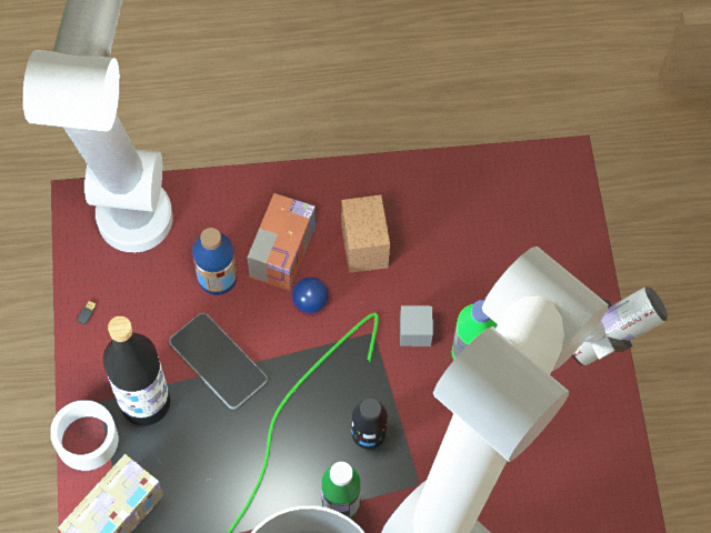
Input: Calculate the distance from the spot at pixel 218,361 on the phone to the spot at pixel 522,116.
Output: ~1.33 m
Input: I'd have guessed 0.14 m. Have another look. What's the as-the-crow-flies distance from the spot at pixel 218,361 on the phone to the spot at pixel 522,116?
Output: ~1.33 m
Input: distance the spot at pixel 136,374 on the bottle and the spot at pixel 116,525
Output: ~0.22 m
